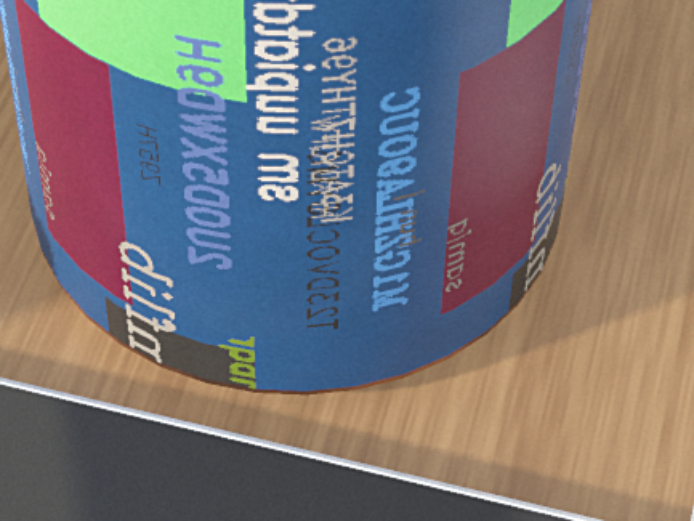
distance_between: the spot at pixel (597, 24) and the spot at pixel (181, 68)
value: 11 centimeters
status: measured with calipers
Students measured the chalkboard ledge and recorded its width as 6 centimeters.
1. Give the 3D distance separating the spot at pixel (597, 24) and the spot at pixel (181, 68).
11 centimeters
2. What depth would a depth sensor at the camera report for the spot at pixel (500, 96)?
Roughly 23.6 centimeters
